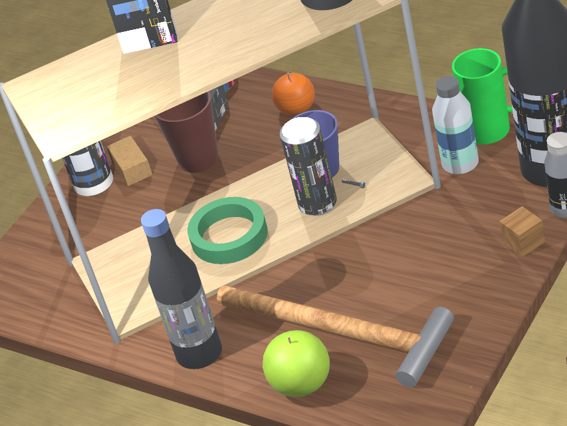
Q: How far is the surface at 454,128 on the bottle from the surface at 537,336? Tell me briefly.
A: approx 0.86 m
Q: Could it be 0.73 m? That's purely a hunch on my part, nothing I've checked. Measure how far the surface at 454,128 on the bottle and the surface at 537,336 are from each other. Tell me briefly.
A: 0.86 m
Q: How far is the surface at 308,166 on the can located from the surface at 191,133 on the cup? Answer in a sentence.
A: That's roughly 0.21 m.
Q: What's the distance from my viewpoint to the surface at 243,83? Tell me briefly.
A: Around 2.44 m.
